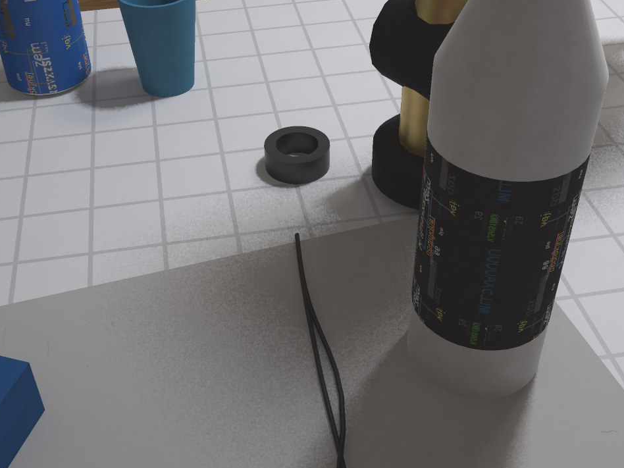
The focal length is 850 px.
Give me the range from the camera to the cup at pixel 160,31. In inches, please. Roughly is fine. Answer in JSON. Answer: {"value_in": 27}
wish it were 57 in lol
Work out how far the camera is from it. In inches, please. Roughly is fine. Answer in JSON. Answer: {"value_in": 27}
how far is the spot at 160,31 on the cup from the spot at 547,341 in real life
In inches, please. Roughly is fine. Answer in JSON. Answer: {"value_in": 15}
